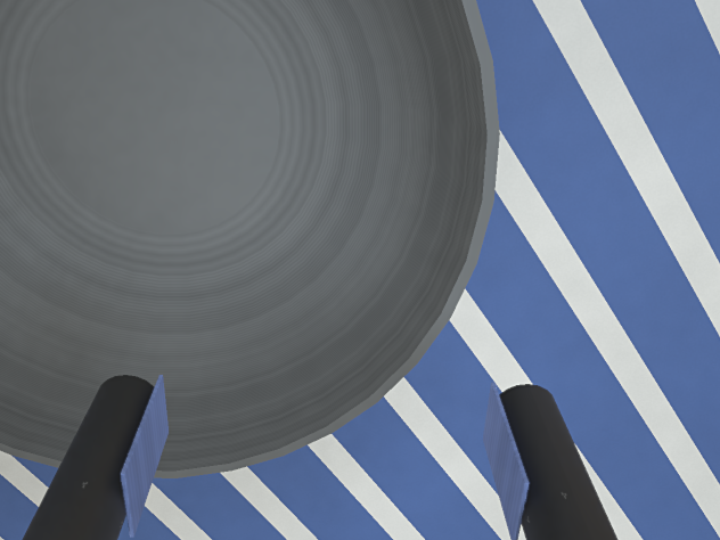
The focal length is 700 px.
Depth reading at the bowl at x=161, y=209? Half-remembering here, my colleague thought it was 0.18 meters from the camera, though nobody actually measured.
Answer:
0.237 meters from the camera.
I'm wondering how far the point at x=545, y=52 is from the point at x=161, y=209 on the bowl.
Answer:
It's about 0.135 meters.
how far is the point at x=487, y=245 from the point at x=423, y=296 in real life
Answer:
I get 0.056 meters.
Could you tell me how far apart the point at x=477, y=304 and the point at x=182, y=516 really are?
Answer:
Approximately 0.161 meters.
